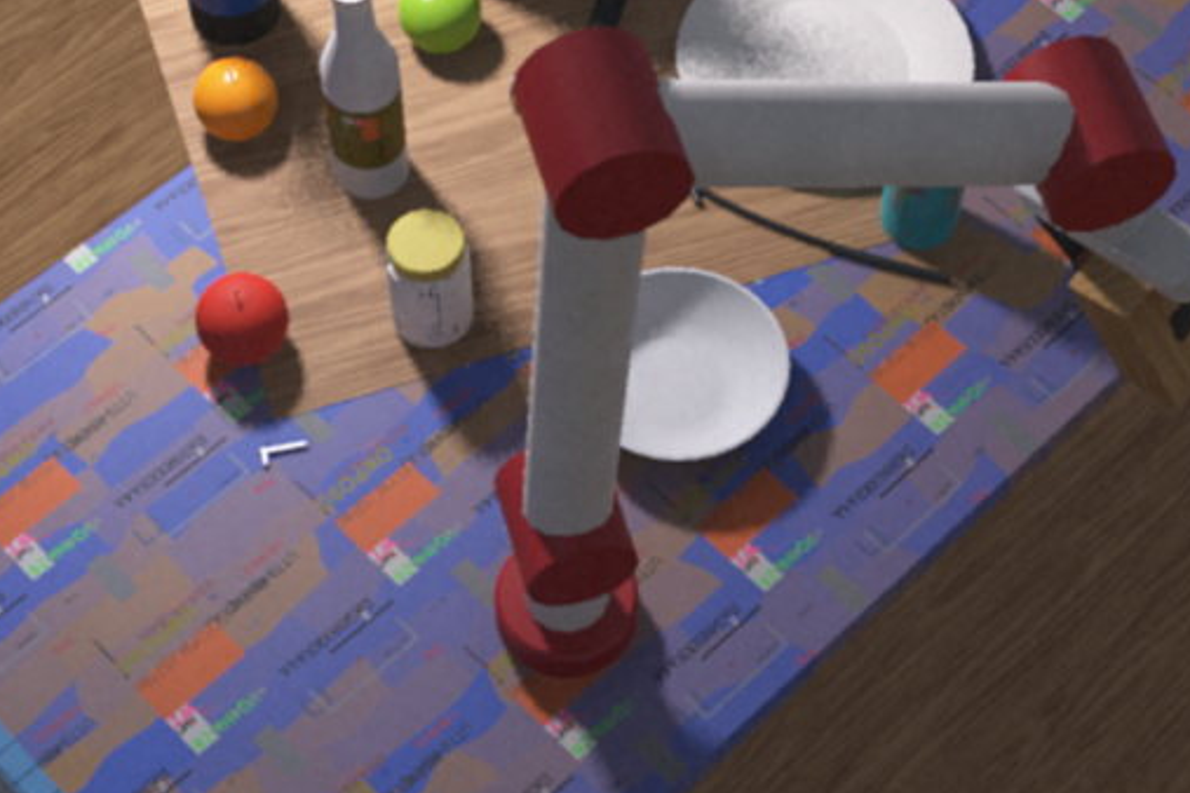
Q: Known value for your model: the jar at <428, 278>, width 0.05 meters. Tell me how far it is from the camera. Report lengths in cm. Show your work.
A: Real span ~ 5.0 cm (from the question)
Opposite edges: (387, 283), (469, 275)
Span in pixels = sqrt((469 - 387)**2 + (283 - 275)**2) = 82 px
Focal length ~ 2640 px
Distance = focal length * real span / span in pixels = 2640 * 5.0 / 82 = 161.0 cm
